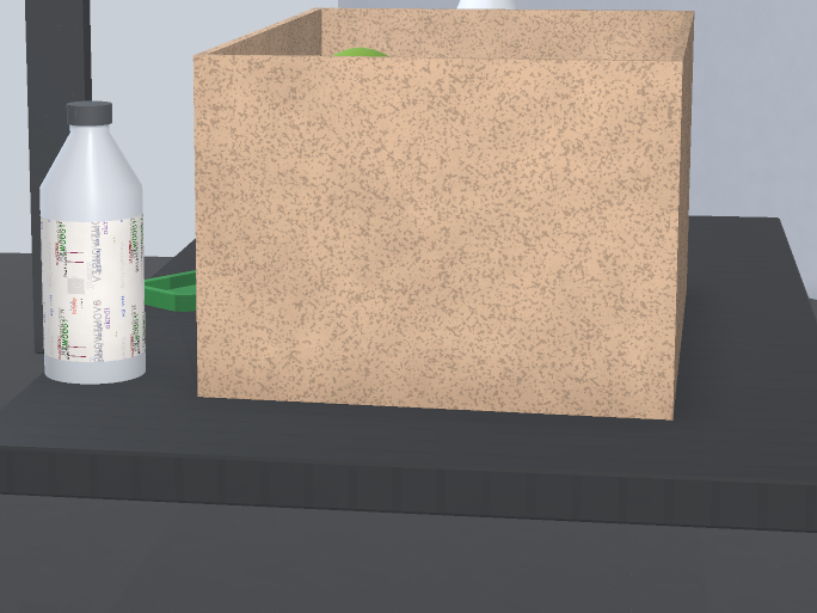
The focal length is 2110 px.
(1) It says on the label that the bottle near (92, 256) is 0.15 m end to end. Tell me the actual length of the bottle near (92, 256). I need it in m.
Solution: 0.15 m
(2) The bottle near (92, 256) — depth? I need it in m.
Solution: approximately 1.12 m
